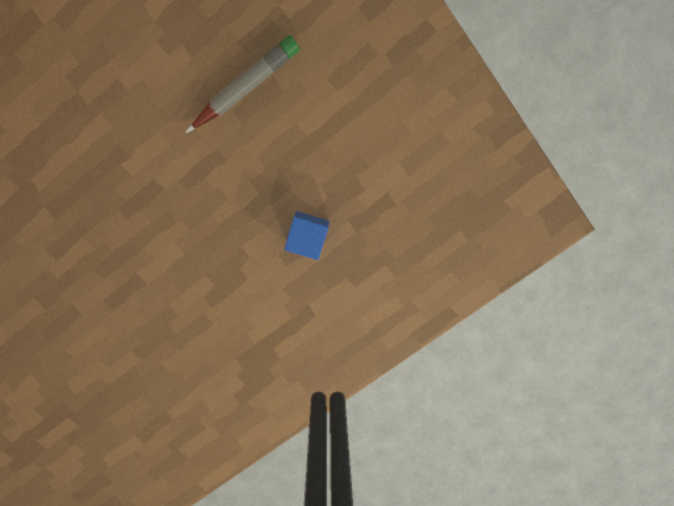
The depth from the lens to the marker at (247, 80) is 39 cm.
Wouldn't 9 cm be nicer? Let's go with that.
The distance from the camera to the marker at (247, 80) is 39 cm.
